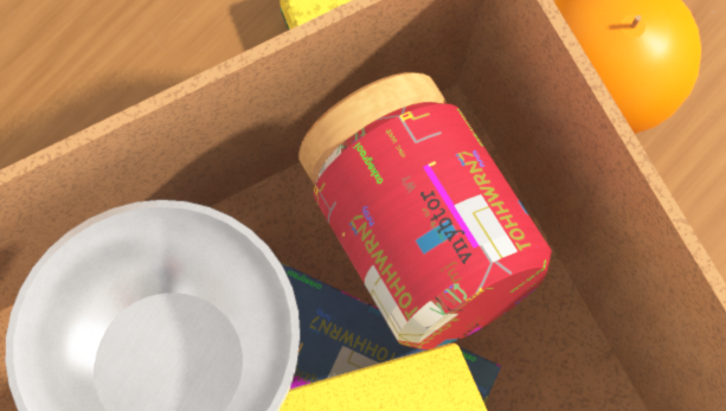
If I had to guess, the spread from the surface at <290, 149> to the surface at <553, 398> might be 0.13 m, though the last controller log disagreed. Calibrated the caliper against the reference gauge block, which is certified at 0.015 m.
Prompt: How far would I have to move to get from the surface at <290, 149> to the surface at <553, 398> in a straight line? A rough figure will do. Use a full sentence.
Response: Taking depth into account, the surface at <290, 149> and the surface at <553, 398> are 0.17 m apart.

